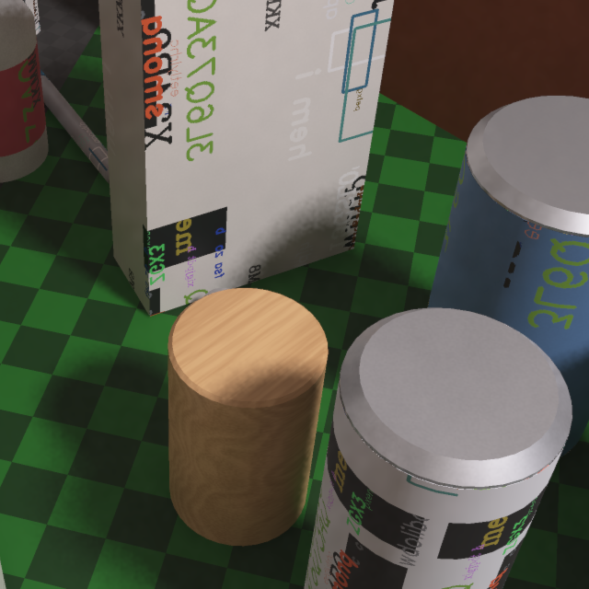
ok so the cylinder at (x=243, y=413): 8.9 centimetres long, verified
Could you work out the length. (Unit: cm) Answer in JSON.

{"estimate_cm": 8.9}

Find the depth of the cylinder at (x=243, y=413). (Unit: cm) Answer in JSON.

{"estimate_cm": 31.1}

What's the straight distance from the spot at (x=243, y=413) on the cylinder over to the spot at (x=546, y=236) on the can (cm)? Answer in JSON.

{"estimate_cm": 10.1}

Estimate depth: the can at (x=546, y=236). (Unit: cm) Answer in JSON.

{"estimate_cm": 30.6}

